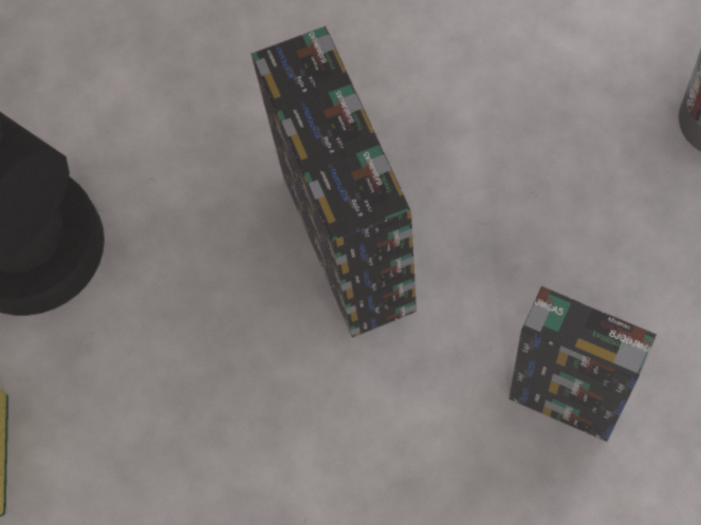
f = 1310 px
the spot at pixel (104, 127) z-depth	120.1 cm
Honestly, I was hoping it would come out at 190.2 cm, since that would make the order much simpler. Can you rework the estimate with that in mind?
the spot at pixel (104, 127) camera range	120.1 cm
